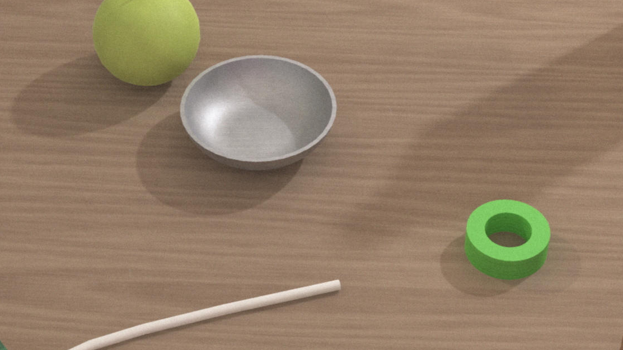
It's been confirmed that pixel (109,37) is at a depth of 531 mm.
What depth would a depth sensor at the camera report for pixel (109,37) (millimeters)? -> 531
